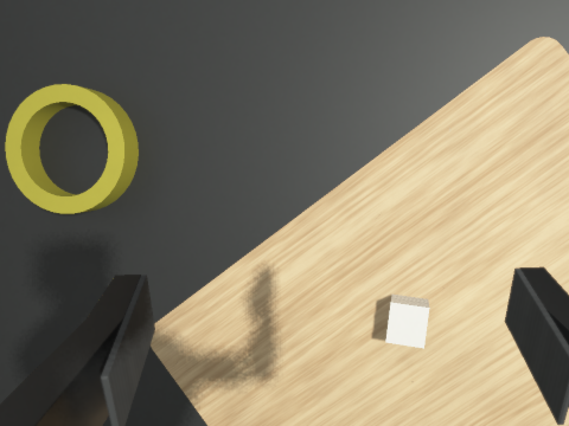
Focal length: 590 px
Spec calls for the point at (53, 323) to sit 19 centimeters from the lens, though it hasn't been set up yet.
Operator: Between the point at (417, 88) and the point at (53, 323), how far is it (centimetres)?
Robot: 36.7 centimeters
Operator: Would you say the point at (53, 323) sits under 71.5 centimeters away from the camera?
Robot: Yes
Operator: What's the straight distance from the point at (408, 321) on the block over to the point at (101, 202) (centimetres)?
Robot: 26 centimeters
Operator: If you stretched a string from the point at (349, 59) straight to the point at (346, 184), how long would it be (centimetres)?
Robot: 9.7 centimeters
